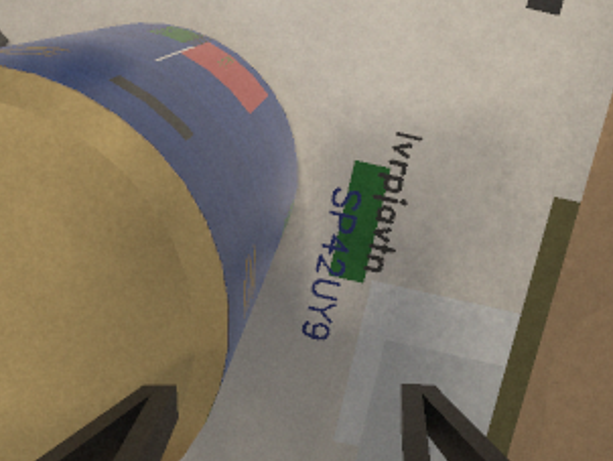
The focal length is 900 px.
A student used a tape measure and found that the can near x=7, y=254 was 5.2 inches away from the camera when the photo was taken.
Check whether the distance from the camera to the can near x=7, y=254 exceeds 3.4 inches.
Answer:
yes
